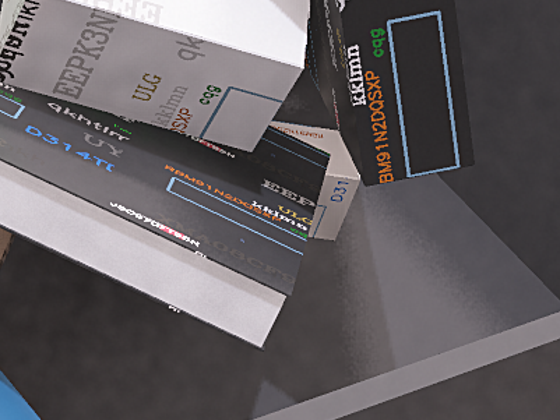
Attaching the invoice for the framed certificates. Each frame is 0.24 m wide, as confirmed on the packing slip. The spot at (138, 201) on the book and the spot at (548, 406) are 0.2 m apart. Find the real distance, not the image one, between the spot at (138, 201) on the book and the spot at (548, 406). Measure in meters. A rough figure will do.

0.2

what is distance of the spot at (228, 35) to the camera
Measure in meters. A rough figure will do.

1.3

